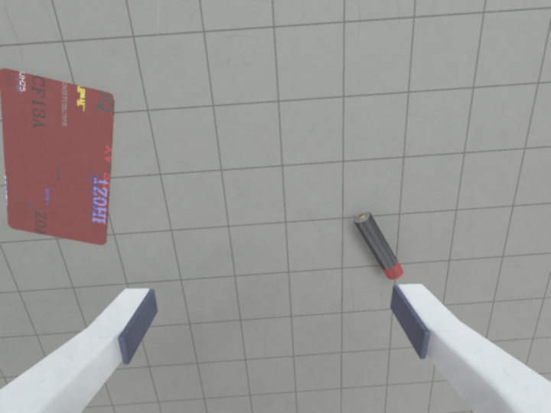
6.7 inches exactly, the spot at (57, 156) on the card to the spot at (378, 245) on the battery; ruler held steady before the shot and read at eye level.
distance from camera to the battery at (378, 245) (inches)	6.3
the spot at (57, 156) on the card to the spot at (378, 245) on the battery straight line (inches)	6.7
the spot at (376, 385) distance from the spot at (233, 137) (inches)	7.5
